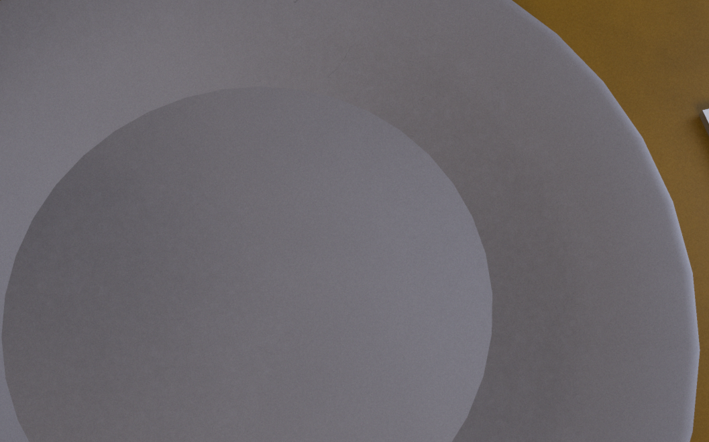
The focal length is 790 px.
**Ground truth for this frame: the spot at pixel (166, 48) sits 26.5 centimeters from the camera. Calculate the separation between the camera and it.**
26.5 centimeters

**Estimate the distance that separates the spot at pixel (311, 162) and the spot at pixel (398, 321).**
Approximately 5.9 centimeters

